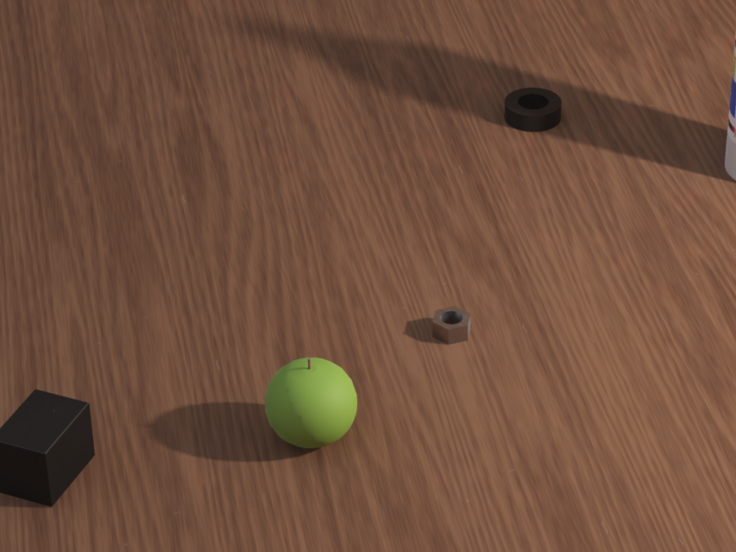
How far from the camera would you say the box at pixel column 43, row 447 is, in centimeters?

Approximately 183 cm.

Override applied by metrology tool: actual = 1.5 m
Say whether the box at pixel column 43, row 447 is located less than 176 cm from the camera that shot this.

yep

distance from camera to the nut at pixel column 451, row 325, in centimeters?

The depth is 166 cm.

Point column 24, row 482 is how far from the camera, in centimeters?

It's 152 cm away.

